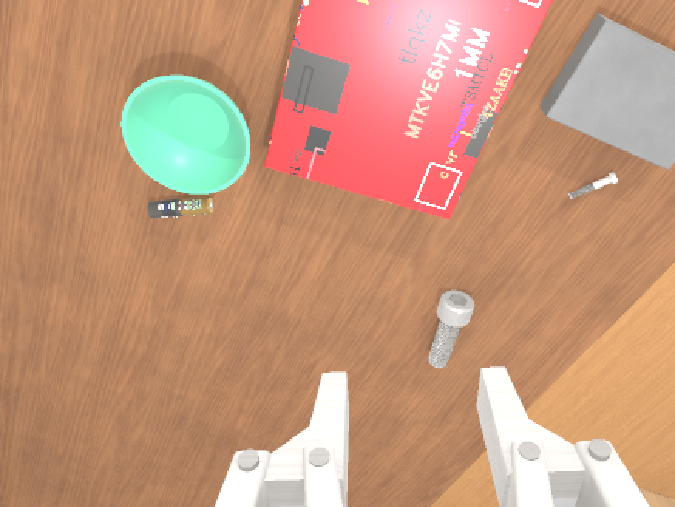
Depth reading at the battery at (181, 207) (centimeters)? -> About 45.4 centimetres
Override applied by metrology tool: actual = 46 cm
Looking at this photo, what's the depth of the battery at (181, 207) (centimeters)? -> 46 centimetres
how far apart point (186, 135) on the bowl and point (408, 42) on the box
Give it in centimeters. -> About 18.6 centimetres
